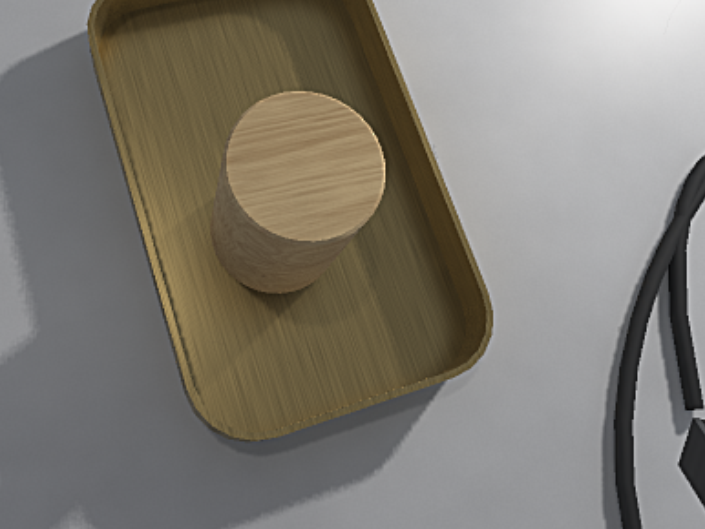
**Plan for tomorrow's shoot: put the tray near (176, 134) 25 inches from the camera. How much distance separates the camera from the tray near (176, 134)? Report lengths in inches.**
approximately 11 inches

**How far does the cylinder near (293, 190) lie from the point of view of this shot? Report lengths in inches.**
approximately 8.4 inches

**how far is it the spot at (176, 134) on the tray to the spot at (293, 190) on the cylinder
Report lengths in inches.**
approximately 3.4 inches

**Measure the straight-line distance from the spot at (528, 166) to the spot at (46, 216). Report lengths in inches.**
approximately 7.3 inches

